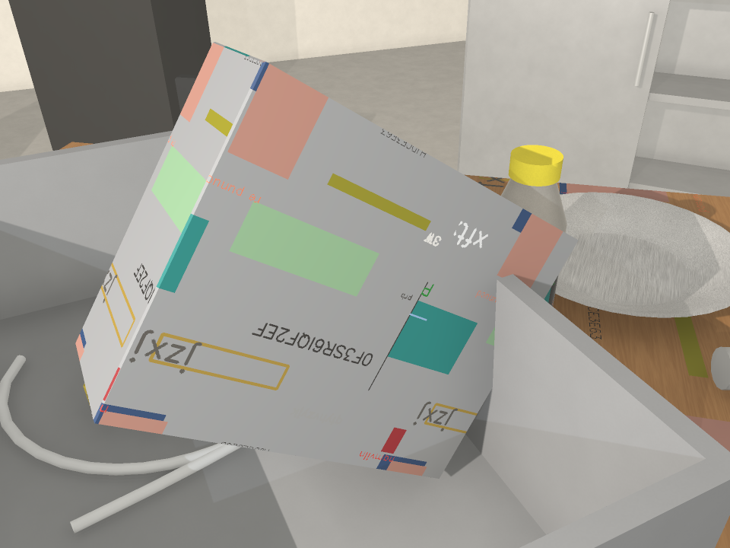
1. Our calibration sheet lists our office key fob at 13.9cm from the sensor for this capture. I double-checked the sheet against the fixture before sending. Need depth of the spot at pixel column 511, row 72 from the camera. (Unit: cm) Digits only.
159.1
